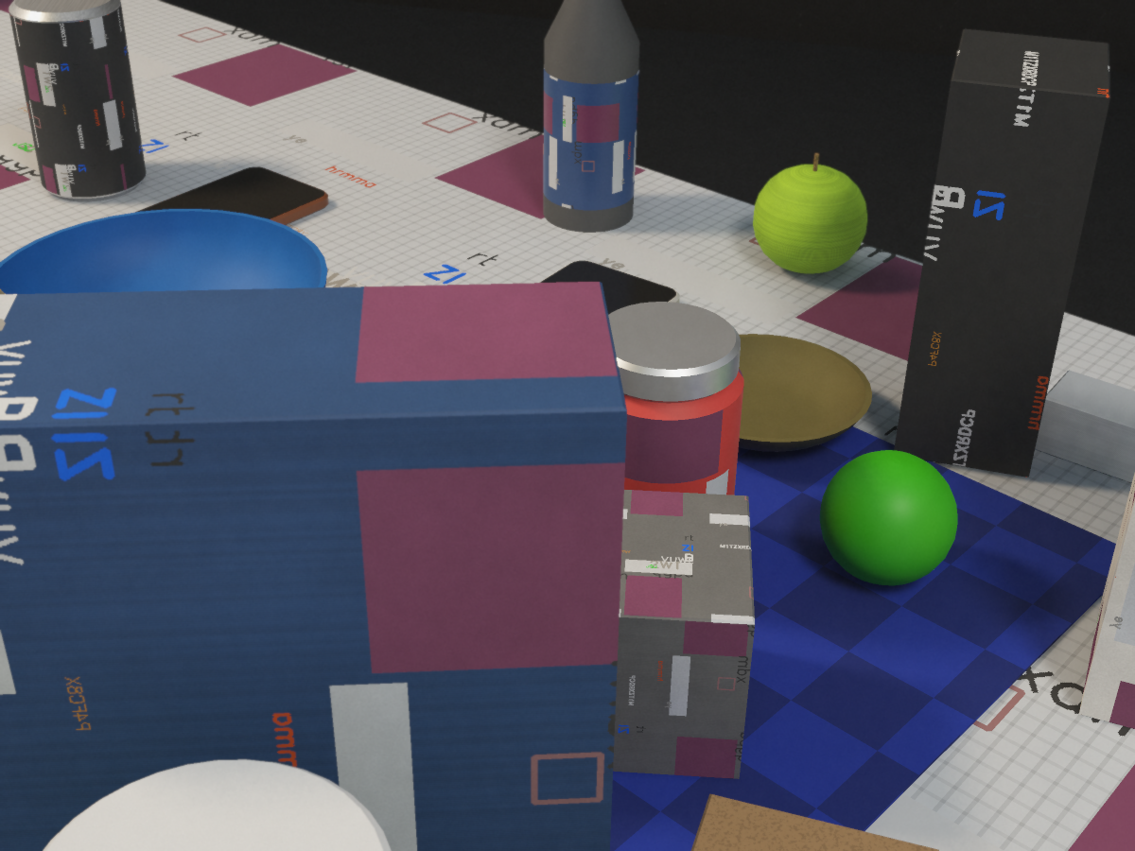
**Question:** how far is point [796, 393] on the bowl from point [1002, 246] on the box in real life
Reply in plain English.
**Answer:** The segment joining point [1002, 246] on the box and point [796, 393] on the bowl has a length of 14.5 cm.

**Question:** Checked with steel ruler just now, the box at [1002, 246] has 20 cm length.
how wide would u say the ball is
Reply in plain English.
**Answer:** In reality, the ball is 5.6 cm wide.

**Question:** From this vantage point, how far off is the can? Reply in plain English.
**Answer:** Seen from the camera, the can lies at a depth of 93.4 cm.

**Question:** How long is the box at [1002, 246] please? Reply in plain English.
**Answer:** The longest visible dimension of the box at [1002, 246] is 20 cm.

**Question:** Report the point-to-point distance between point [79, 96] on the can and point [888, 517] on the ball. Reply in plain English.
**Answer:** From point [79, 96] on the can to point [888, 517] on the ball it is 58.9 cm.

